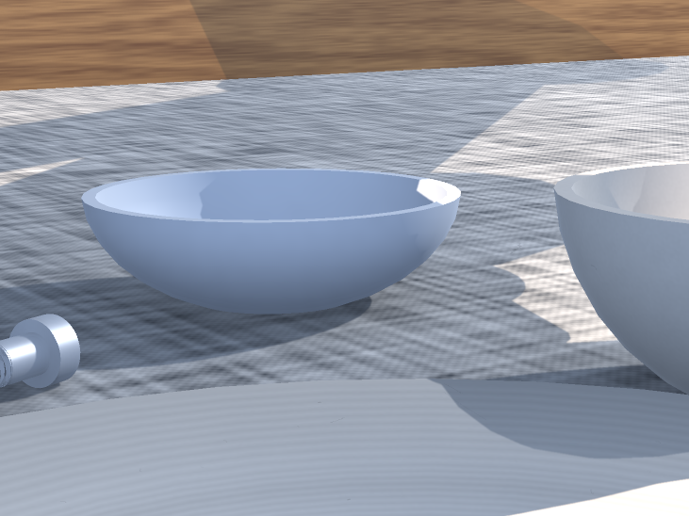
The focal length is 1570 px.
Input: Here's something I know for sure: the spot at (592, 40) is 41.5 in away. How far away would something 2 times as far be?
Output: 83 in
